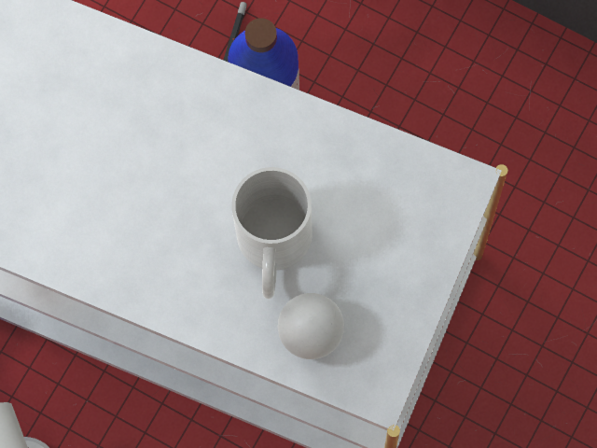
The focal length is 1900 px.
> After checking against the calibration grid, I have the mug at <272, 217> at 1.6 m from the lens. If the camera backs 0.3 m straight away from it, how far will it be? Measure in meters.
1.9 m
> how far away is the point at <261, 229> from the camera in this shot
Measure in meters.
1.6 m
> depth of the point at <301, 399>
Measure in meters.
1.69 m
